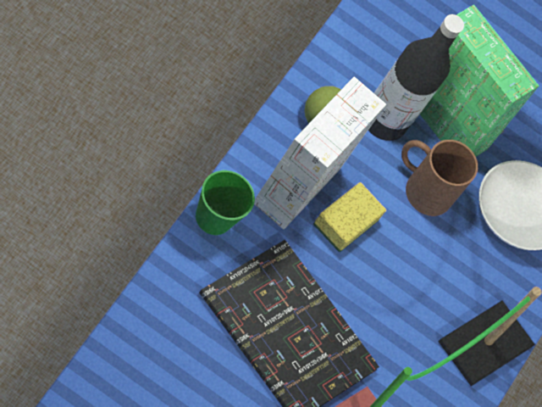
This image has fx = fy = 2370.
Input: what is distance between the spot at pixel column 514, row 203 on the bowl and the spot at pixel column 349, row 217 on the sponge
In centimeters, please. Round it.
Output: approximately 30 cm
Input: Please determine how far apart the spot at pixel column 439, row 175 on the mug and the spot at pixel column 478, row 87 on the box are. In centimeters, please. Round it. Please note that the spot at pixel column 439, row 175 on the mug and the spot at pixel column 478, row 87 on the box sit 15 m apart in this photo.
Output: 15 m can't be right. It looks like about 15 cm.
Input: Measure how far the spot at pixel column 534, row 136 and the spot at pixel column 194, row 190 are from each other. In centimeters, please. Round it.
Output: approximately 92 cm
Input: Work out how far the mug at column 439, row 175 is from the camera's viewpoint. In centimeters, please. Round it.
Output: approximately 356 cm
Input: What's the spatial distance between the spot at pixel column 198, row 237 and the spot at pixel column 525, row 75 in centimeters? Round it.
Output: approximately 55 cm
